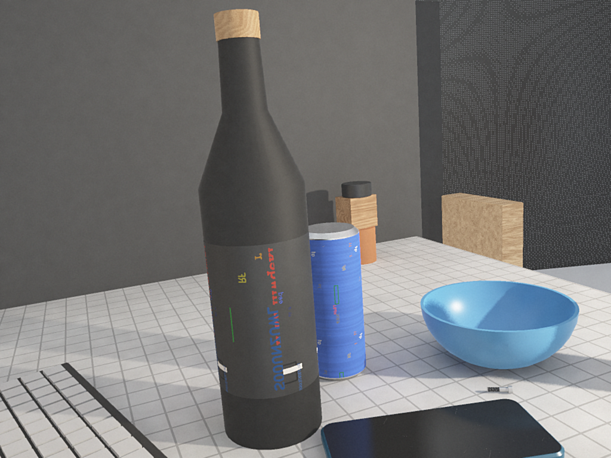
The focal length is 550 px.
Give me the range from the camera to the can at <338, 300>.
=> I'd say 46.4 centimeters.
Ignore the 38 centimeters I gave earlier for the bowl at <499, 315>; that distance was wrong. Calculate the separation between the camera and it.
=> Estimated at 55.5 centimeters.
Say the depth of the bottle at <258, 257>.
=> It's 36.2 centimeters away.
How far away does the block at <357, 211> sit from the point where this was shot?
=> It's about 83.1 centimeters away.
